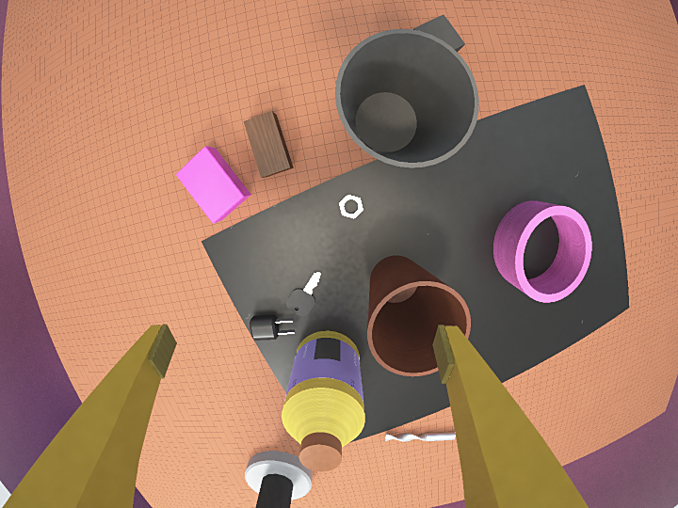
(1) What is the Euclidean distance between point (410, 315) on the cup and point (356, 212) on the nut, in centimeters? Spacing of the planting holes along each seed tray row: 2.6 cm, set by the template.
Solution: About 10.5 cm
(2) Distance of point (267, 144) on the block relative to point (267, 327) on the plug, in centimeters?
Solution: About 17 cm
